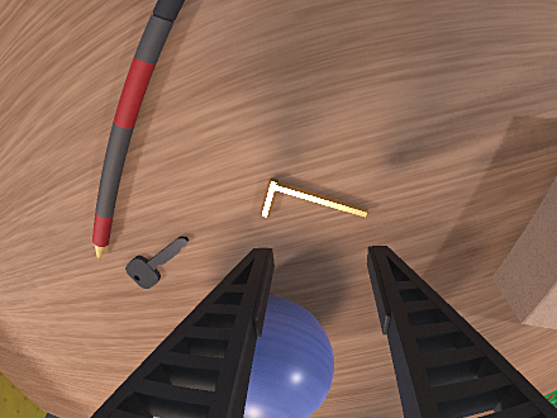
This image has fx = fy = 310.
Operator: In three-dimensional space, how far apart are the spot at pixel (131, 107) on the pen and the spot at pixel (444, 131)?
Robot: 127 mm
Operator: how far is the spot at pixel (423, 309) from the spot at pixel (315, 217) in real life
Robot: 72 mm
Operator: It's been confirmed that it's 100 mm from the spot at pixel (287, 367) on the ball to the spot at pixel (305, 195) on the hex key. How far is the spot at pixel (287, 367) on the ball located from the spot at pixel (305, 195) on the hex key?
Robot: 100 mm
